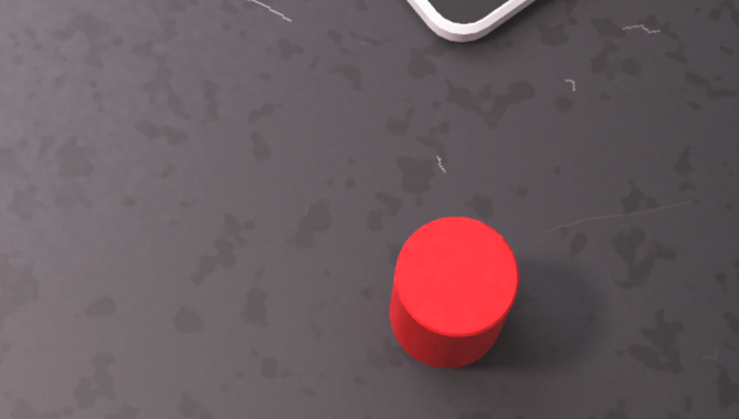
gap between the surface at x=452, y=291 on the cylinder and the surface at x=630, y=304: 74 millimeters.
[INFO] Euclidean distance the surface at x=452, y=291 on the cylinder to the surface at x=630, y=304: 74 millimeters
